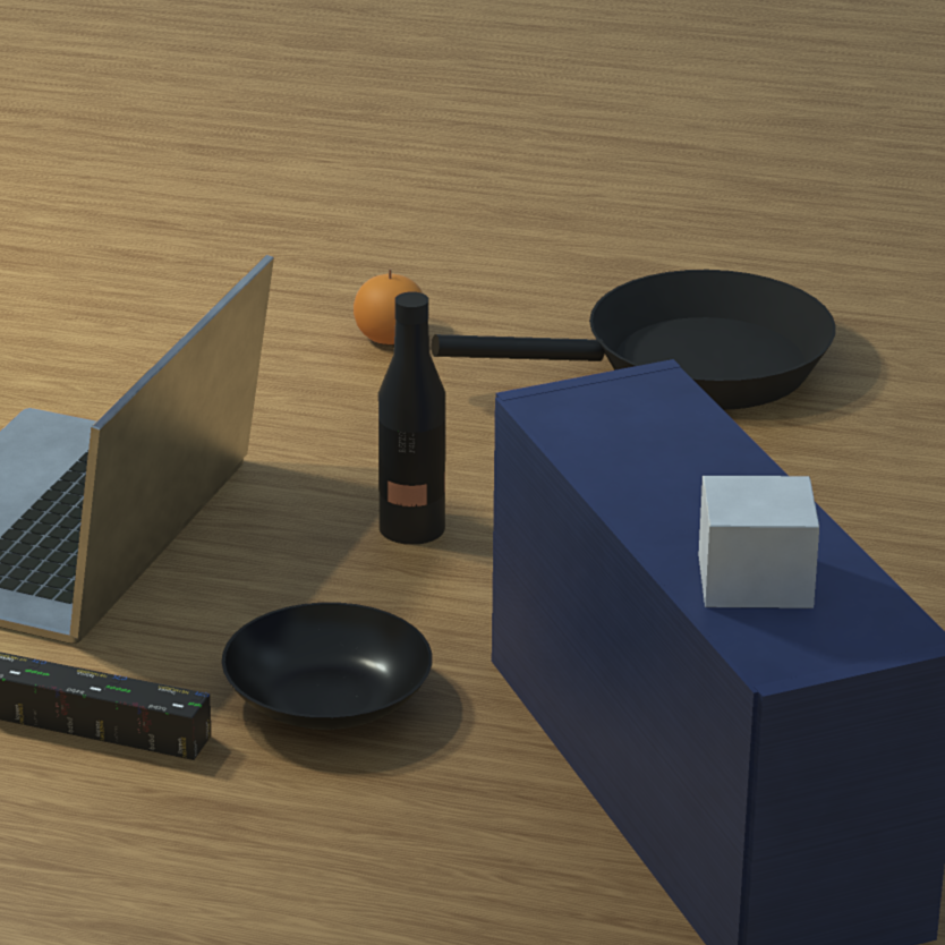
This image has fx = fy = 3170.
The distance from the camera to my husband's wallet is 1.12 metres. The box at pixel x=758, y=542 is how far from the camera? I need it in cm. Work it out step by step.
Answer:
Actual size ≈ 8.2 cm
Edges: (699, 542), (817, 542)
Size in pixels = 817 - 699 = 118 px
Depth = focal length × actual size / size in pixels = 3170 × 8.2 / 118 = 220.3 cm
